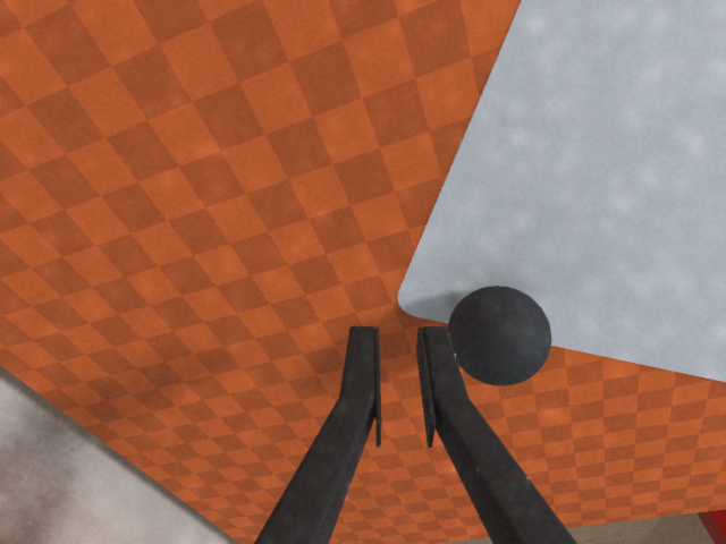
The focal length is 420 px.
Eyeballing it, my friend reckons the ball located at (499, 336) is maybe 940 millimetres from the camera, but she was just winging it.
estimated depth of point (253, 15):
129 millimetres.
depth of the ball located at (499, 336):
161 millimetres.
